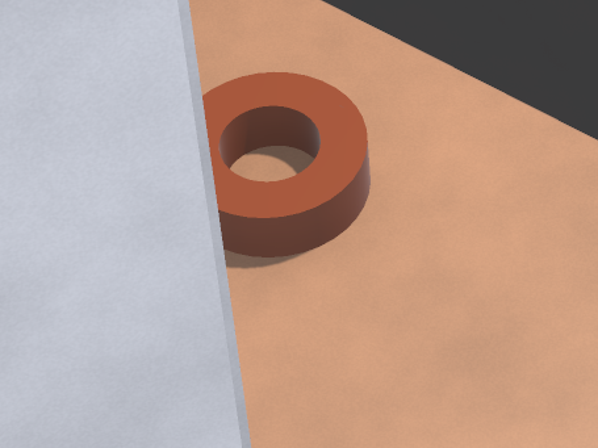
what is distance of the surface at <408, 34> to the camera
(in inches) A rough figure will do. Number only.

60

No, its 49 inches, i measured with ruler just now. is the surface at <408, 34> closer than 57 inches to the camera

yes

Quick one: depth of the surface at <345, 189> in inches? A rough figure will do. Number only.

27

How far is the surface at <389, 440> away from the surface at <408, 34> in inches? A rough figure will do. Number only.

24

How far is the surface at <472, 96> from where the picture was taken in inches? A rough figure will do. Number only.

29

